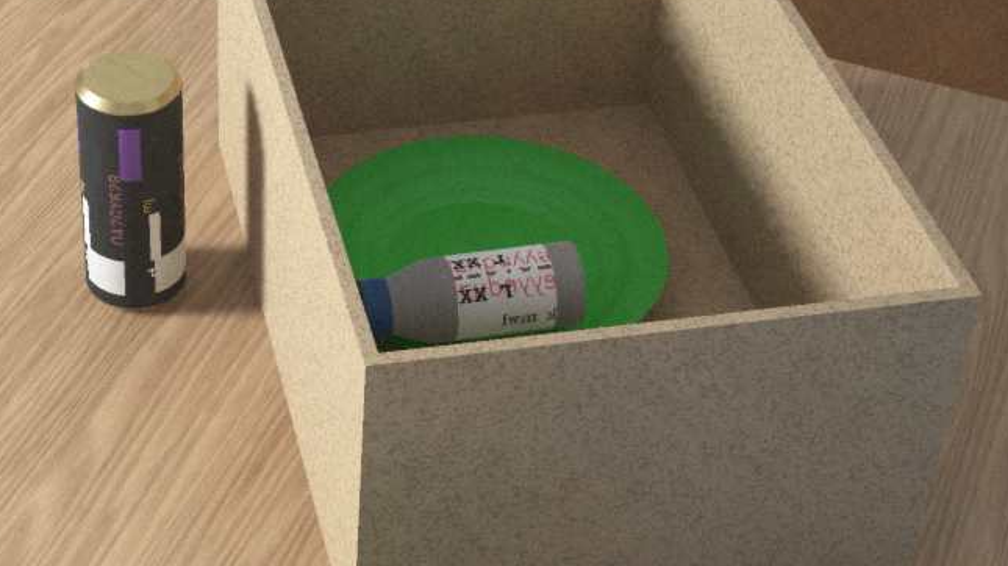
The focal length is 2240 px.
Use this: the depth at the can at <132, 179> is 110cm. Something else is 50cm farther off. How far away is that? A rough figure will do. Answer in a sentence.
That comes to 160cm.
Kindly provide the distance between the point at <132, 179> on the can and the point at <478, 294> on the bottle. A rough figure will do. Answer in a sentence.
I get 18cm.
